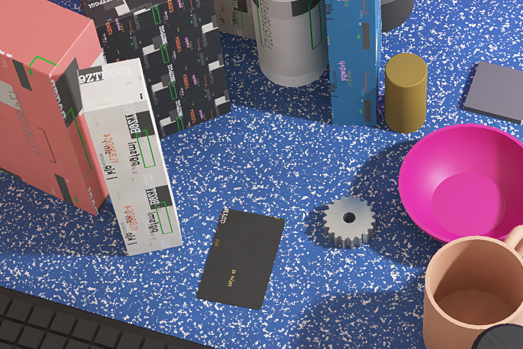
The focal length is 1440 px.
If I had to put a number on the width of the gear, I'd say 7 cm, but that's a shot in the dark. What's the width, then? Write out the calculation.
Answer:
Distance ≈ 116.6 cm
Opposite edges: (323, 223), (374, 221)
Size in pixels = √((374 - 323)² + (223 - 221)²) = 51 px
True size = distance · size in pixels / focal length = 116.6 · 51 / 1440 = 4.1 cm
